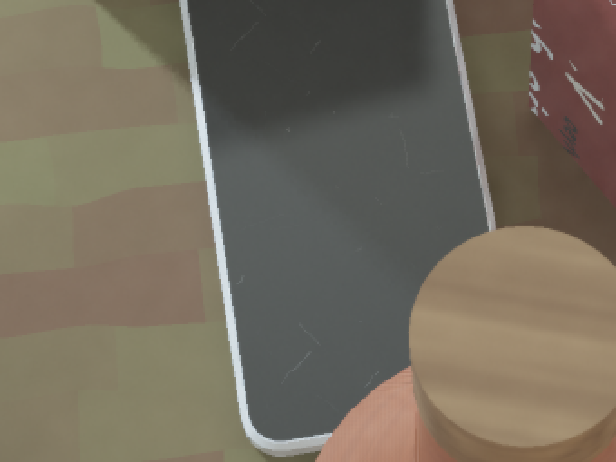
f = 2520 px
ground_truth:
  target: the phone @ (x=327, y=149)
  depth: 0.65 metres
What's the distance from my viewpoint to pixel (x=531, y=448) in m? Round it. 0.32 metres
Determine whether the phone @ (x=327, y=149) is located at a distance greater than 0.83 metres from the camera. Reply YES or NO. NO
